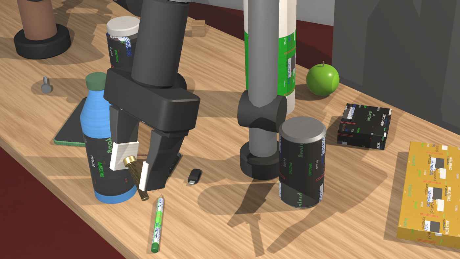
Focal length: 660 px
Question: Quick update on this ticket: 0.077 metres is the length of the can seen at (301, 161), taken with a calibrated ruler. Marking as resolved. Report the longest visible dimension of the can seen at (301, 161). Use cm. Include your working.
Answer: True span ≈ 7.7 cm (given)
There's nothing to calculate: the length is 7.7 cm.
